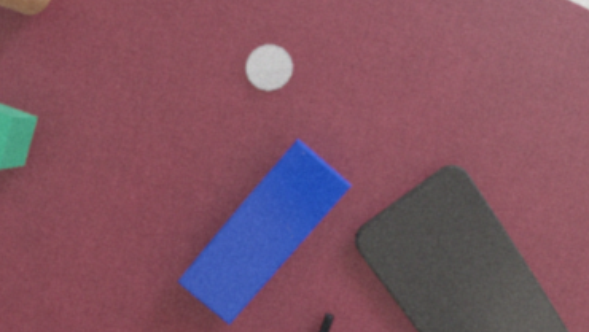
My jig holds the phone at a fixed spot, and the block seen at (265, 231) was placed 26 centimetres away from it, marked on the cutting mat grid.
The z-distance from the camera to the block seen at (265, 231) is 26 centimetres.
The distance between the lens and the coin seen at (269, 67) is 27.2 centimetres.
